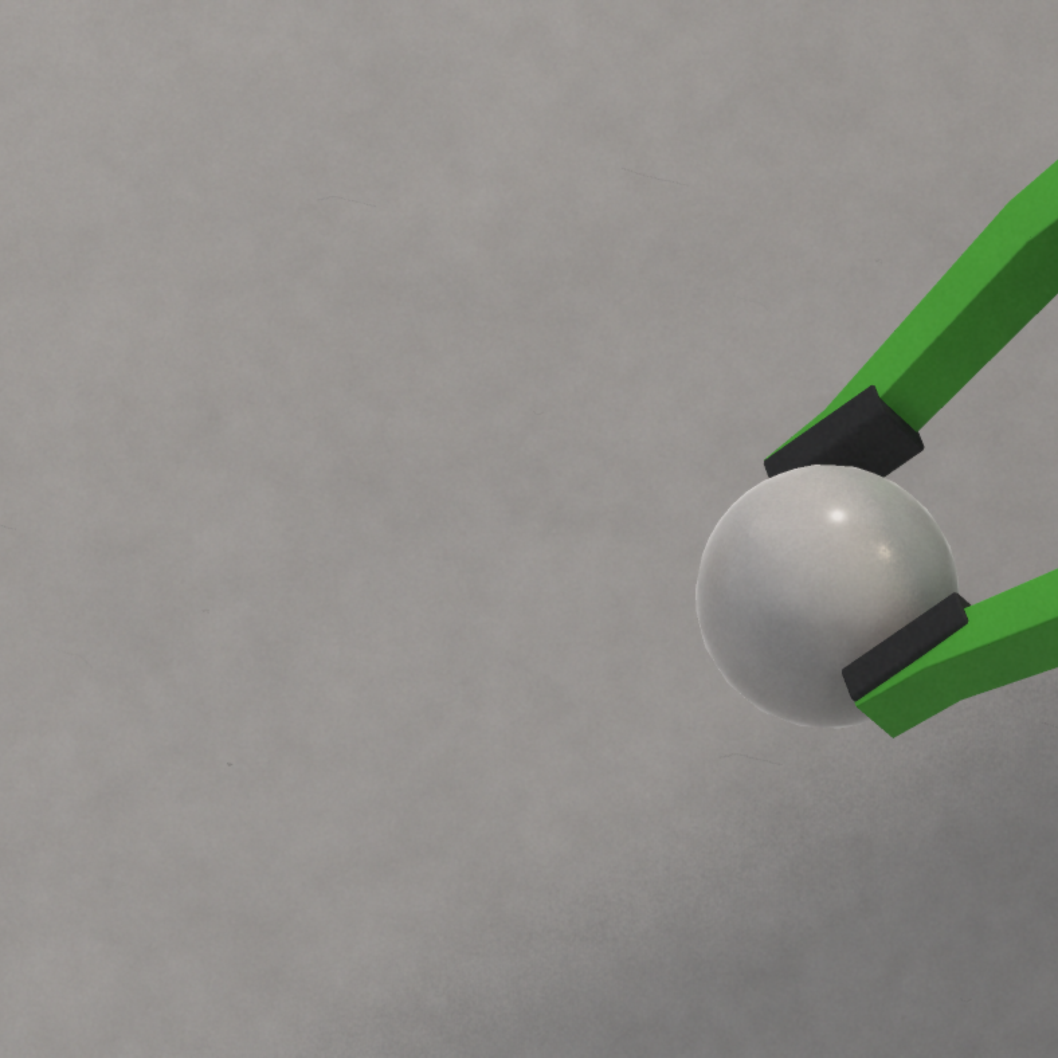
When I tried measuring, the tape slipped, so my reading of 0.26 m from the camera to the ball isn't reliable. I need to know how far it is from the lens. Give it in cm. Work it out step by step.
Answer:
Actual size ≈ 4.5 cm
Opposite edges: (720, 521), (886, 637)
Size in the image = √((886 - 720)² + (637 - 521)²) = 203 px
Focal length ≈ 5860 px
Depth = focal length × actual size / size in the image = 5860 × 4.5 / 203 = 129.9 cm
